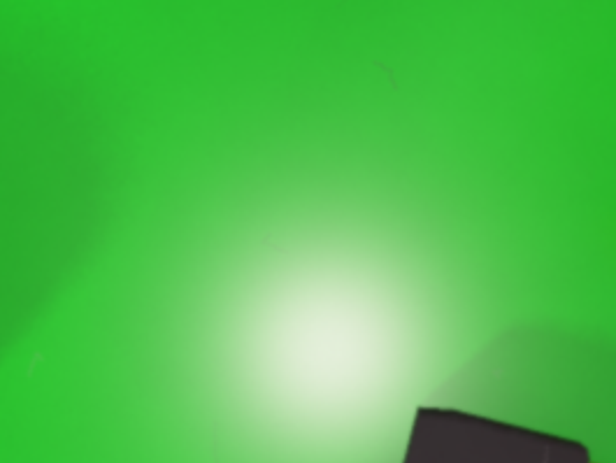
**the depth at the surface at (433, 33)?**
16.8 centimeters

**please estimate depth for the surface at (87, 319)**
17 centimeters

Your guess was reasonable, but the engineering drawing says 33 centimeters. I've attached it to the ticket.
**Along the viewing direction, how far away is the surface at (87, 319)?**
33 centimeters

